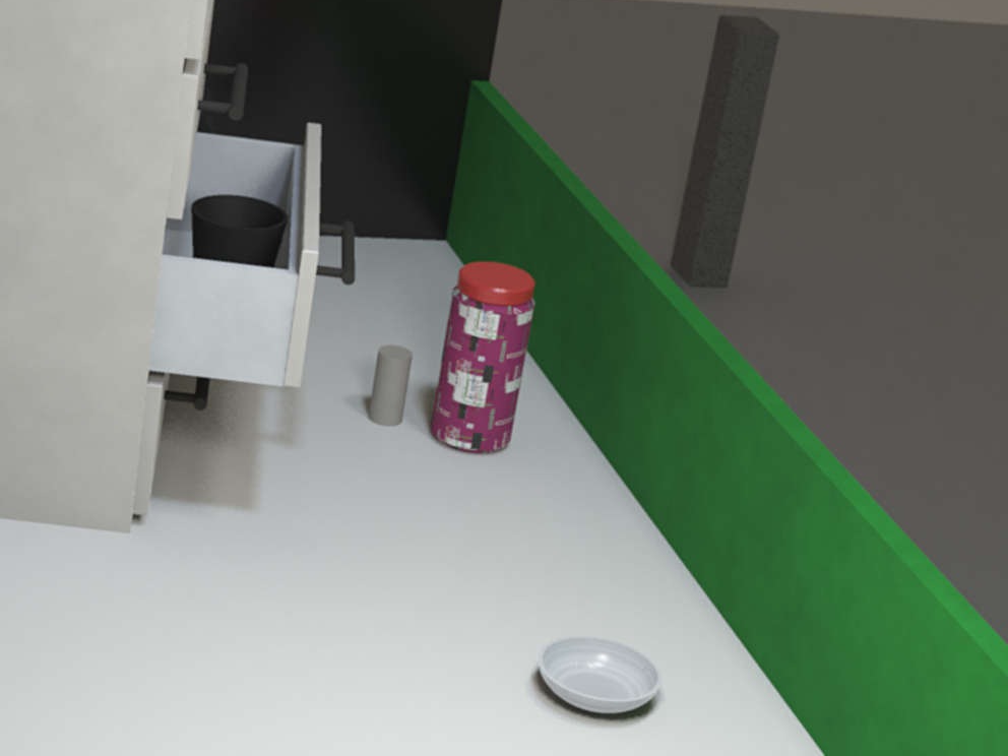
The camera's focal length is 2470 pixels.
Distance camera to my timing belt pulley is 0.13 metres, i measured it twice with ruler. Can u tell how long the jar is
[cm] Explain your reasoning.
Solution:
Depth ≈ 211.3 cm
Edges: (467, 451), (499, 264)
Span in pixels = sqrt((499 - 467)^2 + (451 - 264)^2) = 190 px
True span = depth * span in pixels / focal length = 211.3 * 190 / 2470 = 16.3 cm
